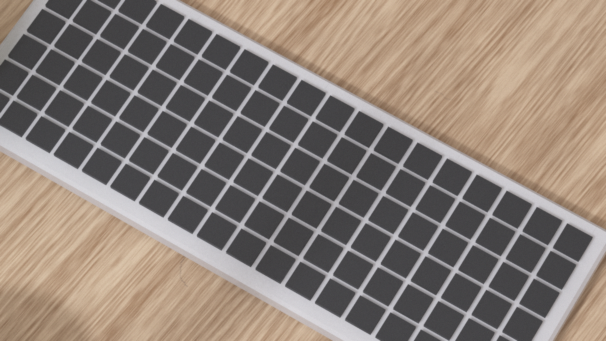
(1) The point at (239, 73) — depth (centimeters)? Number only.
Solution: 121.8
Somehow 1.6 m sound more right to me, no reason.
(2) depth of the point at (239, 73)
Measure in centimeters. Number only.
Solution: 121.8
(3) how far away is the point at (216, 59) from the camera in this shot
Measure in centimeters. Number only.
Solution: 122.1
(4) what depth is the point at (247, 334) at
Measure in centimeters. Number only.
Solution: 117.2
